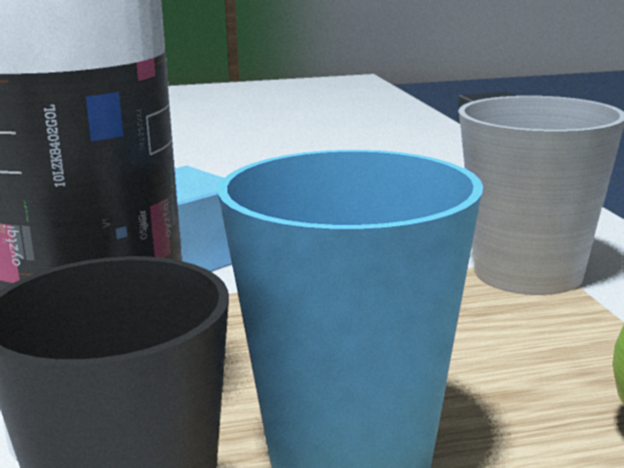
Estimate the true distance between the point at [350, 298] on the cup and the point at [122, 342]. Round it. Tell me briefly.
approx 8 centimetres
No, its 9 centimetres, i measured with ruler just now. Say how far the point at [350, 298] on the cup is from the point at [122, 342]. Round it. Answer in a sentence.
I get 9 centimetres.
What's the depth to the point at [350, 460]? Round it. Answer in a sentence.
That's 31 centimetres.
